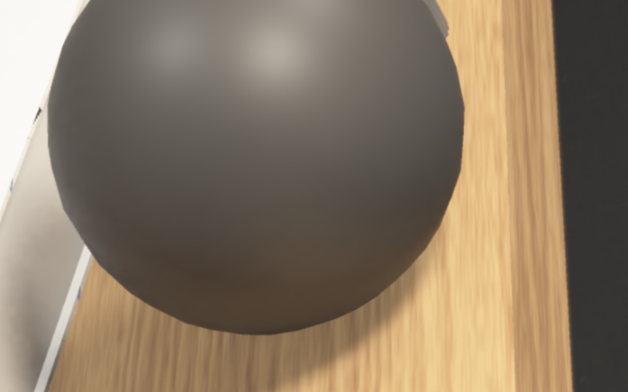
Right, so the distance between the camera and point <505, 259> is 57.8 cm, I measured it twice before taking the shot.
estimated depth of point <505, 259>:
57.8 cm
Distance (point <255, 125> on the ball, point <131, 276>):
3.7 cm
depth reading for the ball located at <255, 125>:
54 cm
